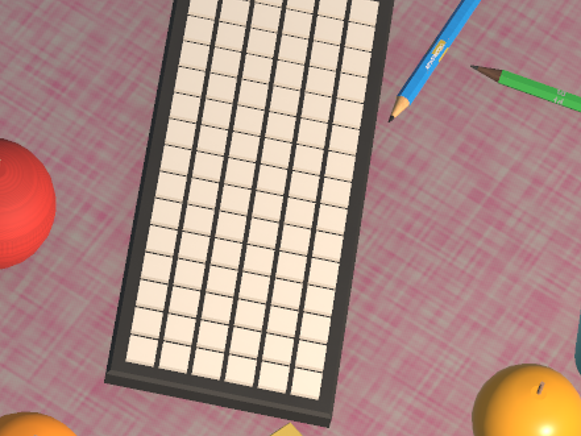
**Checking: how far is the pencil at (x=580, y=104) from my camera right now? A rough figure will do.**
10 feet.

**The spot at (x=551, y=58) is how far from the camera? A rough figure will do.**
10 feet.

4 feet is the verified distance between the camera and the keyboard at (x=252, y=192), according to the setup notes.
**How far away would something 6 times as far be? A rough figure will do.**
24 feet.

